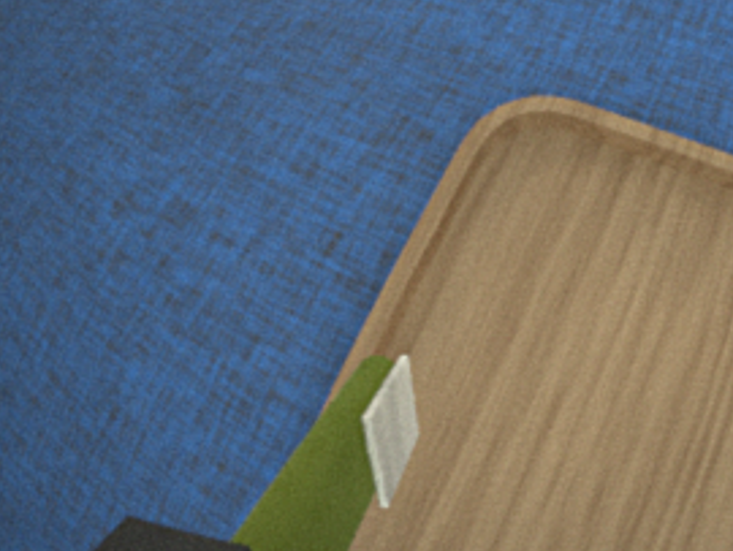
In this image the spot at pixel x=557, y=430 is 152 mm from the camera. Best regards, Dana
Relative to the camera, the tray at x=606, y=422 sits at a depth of 149 mm.
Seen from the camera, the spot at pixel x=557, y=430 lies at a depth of 152 mm.
